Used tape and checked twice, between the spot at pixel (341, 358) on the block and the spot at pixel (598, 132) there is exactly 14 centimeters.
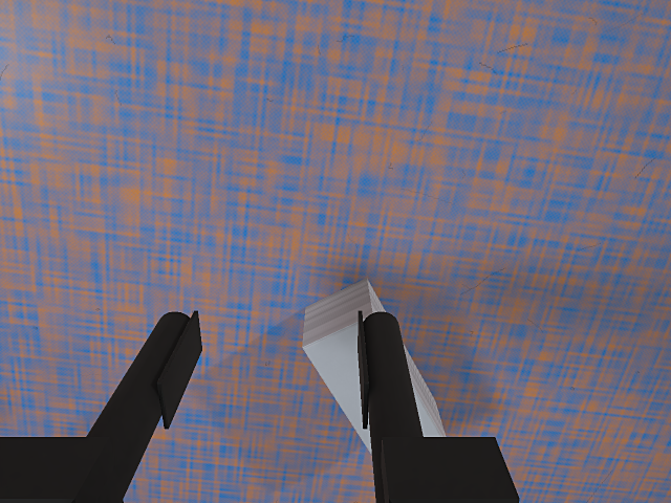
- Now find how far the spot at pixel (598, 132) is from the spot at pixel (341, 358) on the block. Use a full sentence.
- The distance from the spot at pixel (341, 358) on the block to the spot at pixel (598, 132) is 14 centimeters.
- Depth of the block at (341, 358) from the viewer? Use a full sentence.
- The depth of the block at (341, 358) is 20.9 centimeters.
